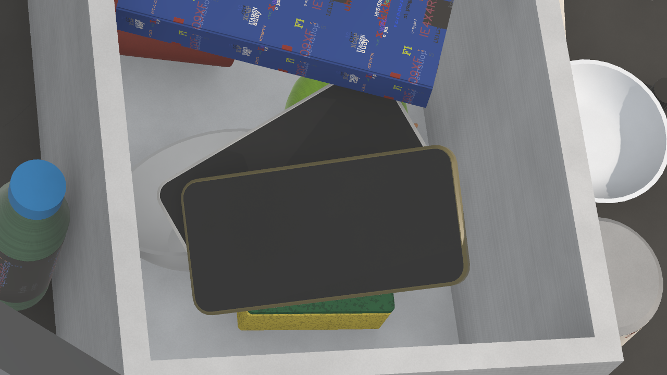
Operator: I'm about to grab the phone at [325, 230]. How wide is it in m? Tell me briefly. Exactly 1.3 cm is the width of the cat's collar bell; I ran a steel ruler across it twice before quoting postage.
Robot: Around 0.08 m across.
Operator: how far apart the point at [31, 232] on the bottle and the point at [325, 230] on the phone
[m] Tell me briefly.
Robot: Roughly 0.16 m in a straight line.
